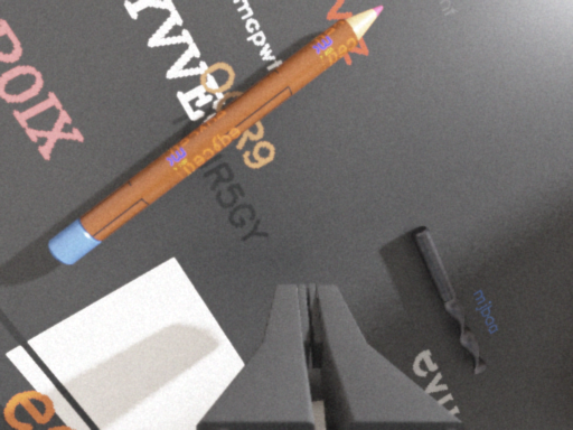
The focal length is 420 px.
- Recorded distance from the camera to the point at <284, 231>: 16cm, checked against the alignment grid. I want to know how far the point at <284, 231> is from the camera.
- 16cm
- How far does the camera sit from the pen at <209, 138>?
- 14cm
